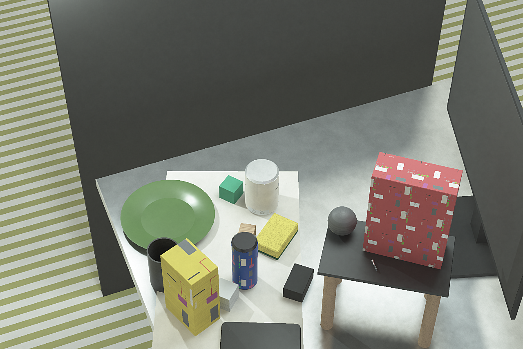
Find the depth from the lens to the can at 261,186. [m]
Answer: Roughly 2.22 meters
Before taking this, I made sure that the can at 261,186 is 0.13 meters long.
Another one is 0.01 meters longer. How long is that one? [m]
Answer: 0.14 meters
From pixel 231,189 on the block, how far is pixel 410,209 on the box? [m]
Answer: Roughly 0.56 meters
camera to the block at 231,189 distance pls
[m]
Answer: Roughly 2.37 meters
